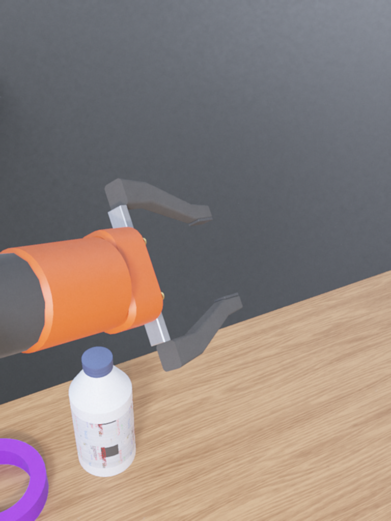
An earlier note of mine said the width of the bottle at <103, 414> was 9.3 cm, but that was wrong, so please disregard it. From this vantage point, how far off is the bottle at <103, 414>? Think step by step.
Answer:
Real size ≈ 6.2 cm
Endpoints: (72, 413), (132, 409)
Size in pixels = √((132 - 72)² + (413 - 409)²) = 60 px
Focal length ≈ 640 px
Distance = focal length × real size / size in pixels = 640 × 6.2 / 60 = 66.1 cm
